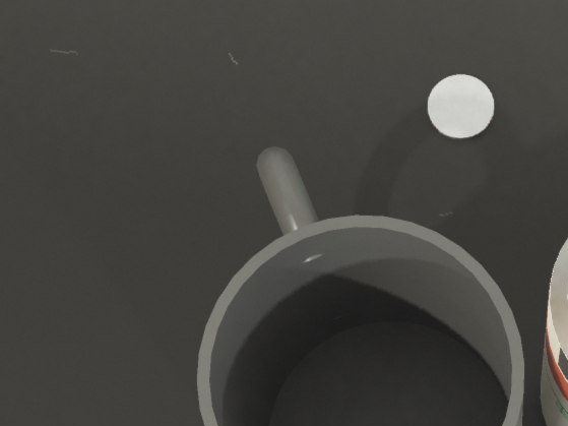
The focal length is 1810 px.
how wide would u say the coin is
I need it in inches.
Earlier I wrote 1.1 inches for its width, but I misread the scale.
0.8 inches

